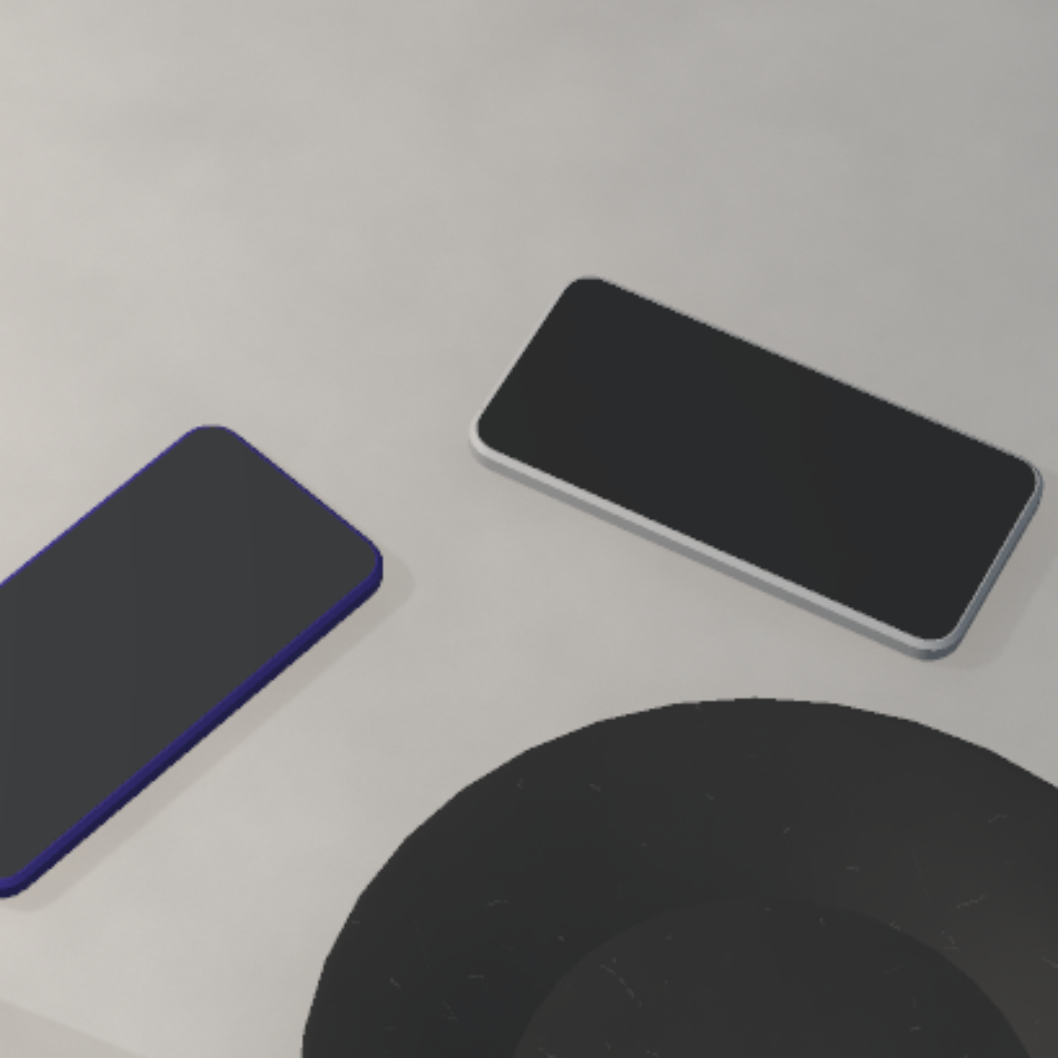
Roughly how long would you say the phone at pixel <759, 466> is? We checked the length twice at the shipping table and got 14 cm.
14 cm.

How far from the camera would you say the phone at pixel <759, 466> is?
117.4 cm.

